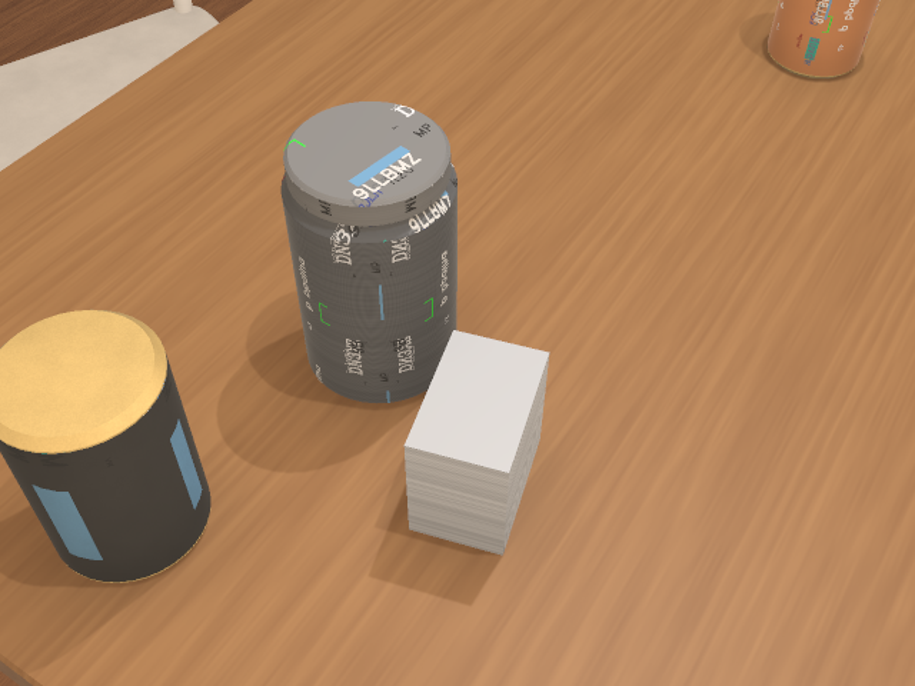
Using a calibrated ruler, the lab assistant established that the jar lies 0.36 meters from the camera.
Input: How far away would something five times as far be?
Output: 1.8 meters
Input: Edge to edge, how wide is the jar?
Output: 0.063 meters
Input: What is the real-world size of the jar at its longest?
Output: 0.122 meters
